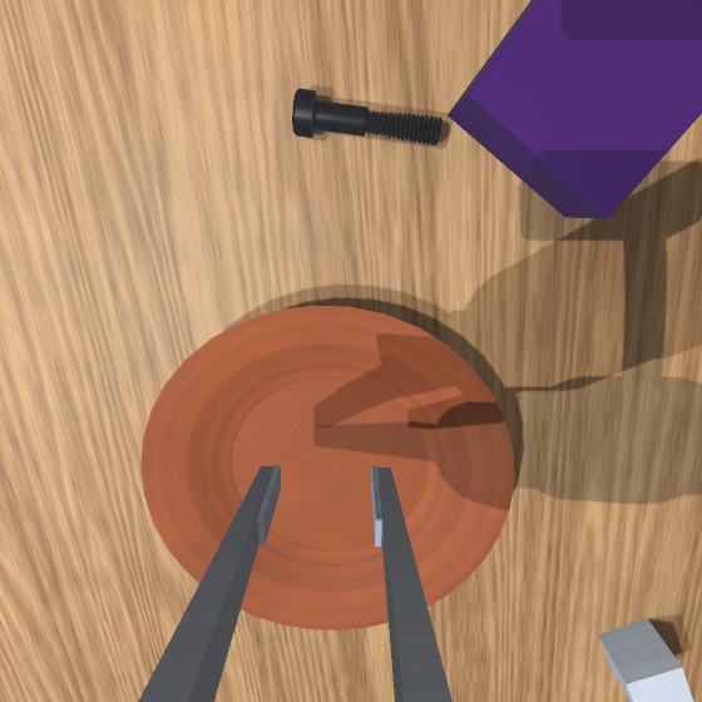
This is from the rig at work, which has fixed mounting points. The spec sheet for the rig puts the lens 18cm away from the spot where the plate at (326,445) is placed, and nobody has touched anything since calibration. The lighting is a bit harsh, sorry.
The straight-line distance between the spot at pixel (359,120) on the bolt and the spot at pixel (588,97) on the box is 6.3cm.
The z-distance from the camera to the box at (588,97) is 11.9cm.
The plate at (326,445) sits 18cm from the camera.
